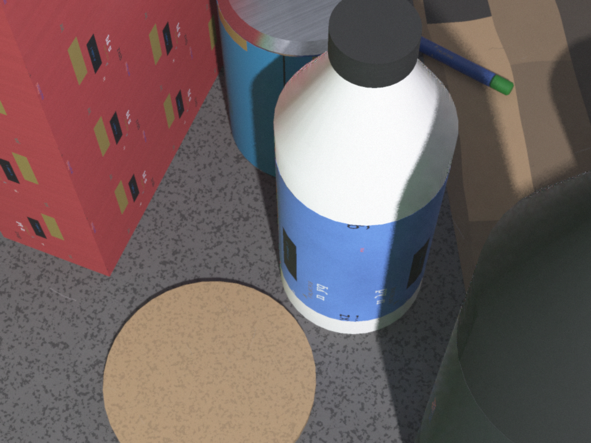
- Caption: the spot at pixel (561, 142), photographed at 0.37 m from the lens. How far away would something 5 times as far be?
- 1.85 m.
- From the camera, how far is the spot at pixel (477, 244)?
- ~0.351 m.
